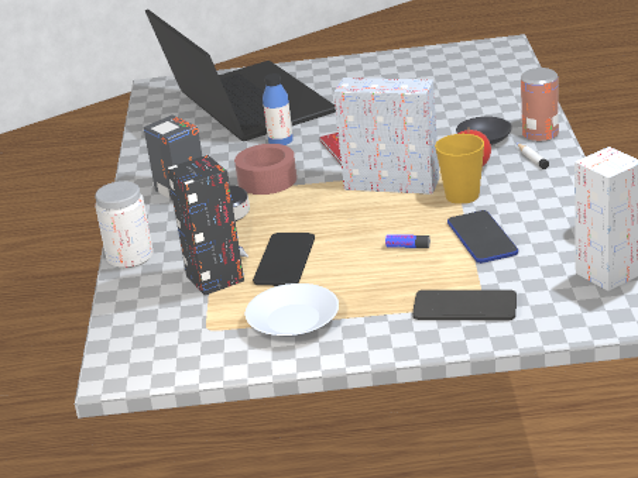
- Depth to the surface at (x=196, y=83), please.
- It's 267 centimeters away.
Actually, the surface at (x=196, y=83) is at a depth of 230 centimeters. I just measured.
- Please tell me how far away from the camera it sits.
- 230 centimeters, going by the figure you gave.
